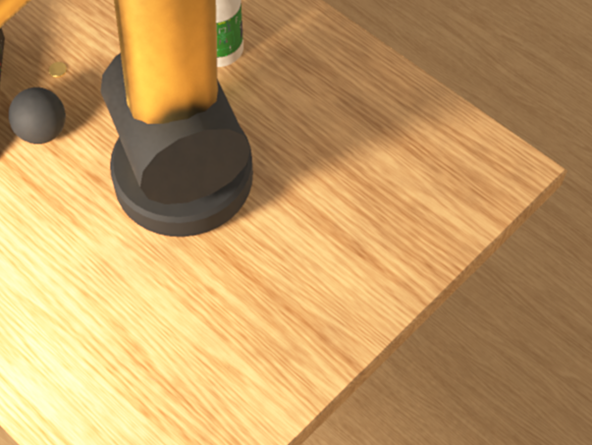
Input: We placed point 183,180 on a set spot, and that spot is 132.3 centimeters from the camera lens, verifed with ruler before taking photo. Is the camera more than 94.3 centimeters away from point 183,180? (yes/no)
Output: yes
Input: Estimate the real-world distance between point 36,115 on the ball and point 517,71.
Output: about 157.3 centimeters
